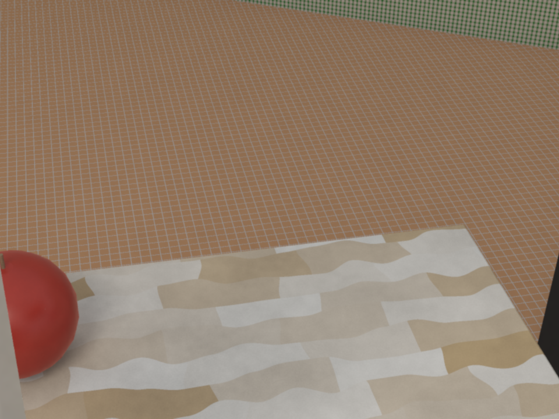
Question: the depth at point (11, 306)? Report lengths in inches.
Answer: 22.8 inches

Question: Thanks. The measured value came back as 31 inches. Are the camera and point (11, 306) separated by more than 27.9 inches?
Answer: yes

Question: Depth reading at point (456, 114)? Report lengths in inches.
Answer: 128.2 inches

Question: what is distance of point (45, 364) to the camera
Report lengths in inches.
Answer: 32.2 inches

